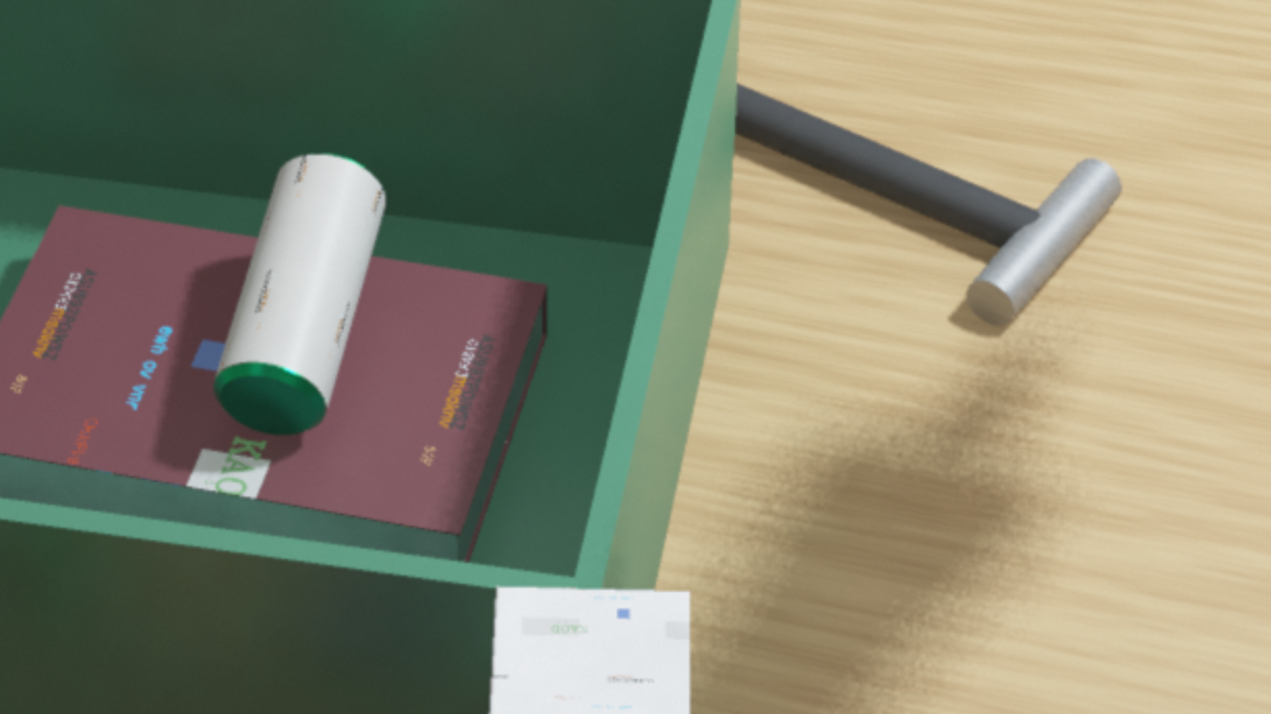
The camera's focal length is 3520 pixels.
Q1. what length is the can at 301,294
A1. approx. 0.5 feet

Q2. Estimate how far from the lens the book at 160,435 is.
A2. approx. 5.3 feet

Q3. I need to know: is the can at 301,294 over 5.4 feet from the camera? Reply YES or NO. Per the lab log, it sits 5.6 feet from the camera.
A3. YES

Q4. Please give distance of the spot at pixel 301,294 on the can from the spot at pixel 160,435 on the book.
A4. approx. 0.3 feet

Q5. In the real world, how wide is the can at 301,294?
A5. approx. 0.2 feet

